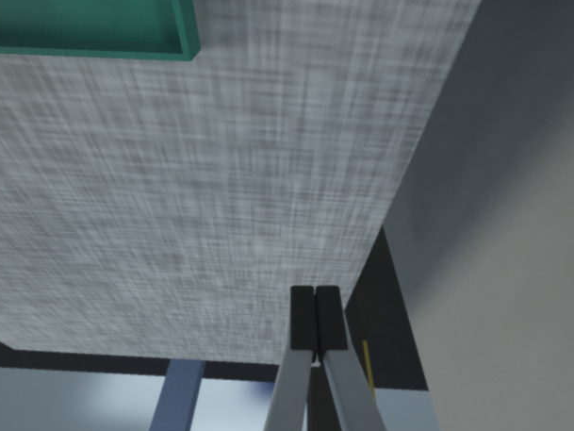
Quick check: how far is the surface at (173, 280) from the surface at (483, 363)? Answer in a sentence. It comes to 49.5 cm.
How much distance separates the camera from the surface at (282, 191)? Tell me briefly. Somewhere near 25.6 cm.
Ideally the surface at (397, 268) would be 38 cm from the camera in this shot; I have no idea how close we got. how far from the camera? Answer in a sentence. I'd estimate 79.6 cm.
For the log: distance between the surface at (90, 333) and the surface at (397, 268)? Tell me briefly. Estimated: 73.6 cm.
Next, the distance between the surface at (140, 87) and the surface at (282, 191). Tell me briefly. Around 13.3 cm, point to point.
